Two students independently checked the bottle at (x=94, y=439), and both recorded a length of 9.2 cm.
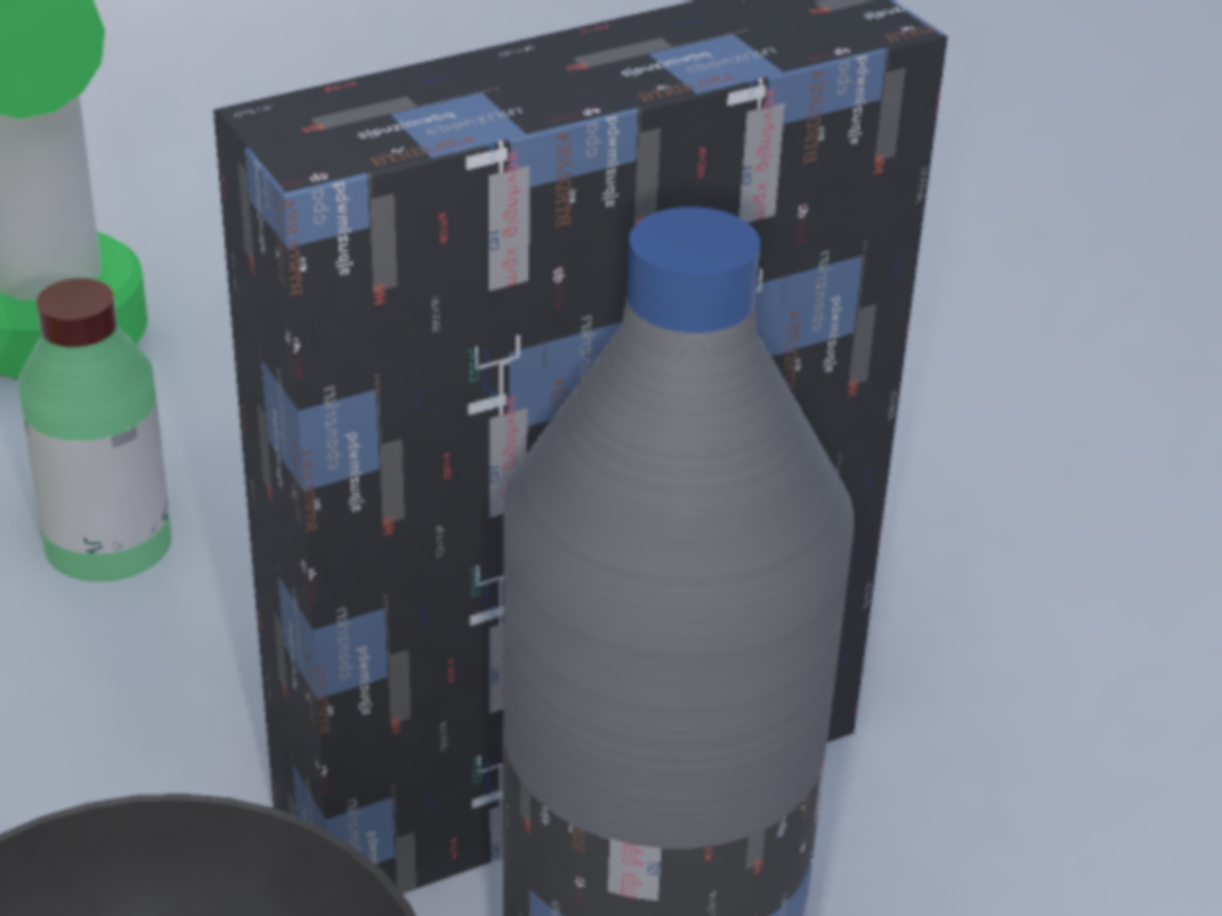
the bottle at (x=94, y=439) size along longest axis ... 9.2 cm
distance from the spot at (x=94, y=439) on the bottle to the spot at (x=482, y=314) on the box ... 19.5 cm
